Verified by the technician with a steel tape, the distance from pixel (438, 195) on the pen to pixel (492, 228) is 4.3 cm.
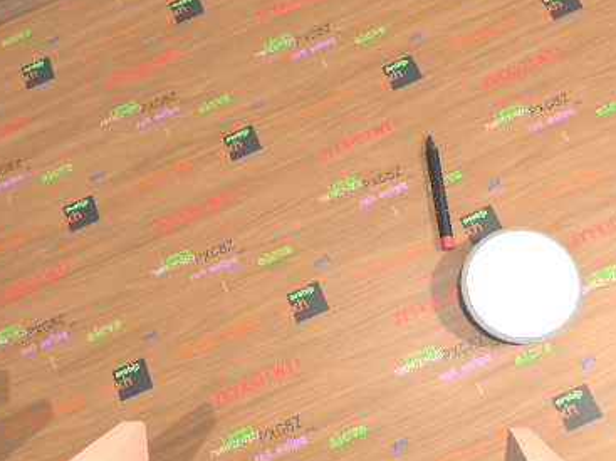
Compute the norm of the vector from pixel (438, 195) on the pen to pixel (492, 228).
Using the given value, 4.3 cm.

